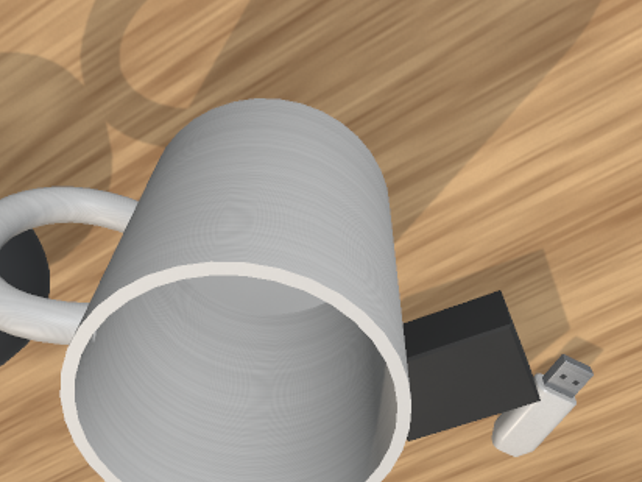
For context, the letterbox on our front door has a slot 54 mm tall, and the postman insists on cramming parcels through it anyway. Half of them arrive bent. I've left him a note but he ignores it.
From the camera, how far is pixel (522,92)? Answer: Looks like 235 mm.
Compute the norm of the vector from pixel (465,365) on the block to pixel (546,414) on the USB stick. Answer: Straight line: 44 mm.
